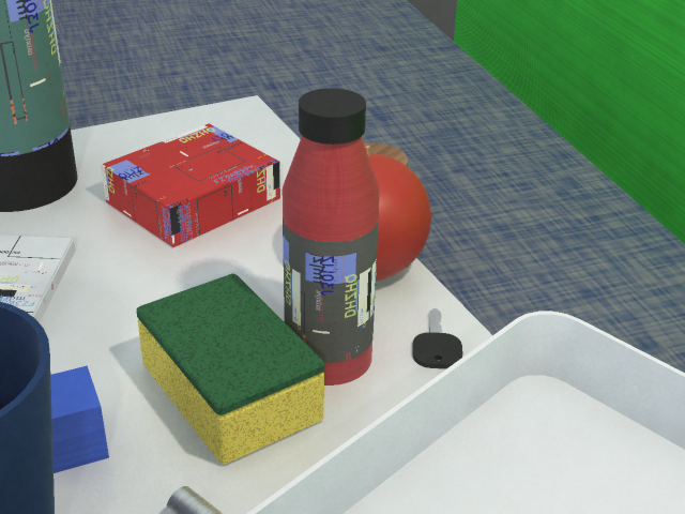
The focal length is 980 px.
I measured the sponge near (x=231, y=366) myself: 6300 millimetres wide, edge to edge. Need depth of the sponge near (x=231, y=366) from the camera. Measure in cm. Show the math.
6300 millimetres can't be right, so I'll go by the picture.
Physical size ≈ 6.5 cm
Edges: (175, 405), (282, 322)
Size in pixels = sqrt((282 - 175)^2 + (405 - 322)^2) = 135 px
Distance from the camera = focal length * physical size / size in pixels = 980 * 6.5 / 135 = 47.2 cm
